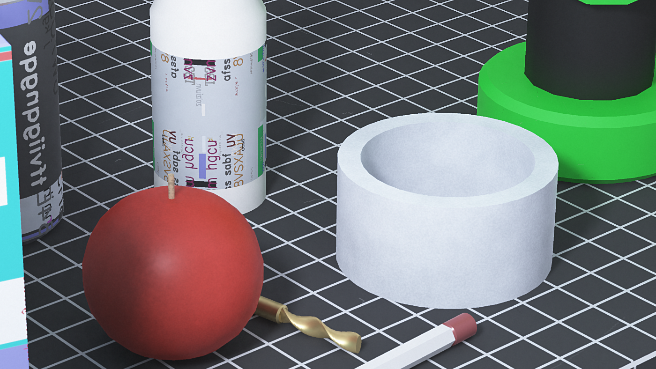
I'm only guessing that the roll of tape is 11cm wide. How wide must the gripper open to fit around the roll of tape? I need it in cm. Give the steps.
Depth: about 94.3 cm
Endpoints: (337, 208), (555, 213)
Apparent span = sqrt((555 - 337)^2 + (213 - 208)^2) = 218 px
Focal length: about 2190 px
Real span = depth * apparent span / focal length = 94.3 * 218 / 2190 = 9.4 cm
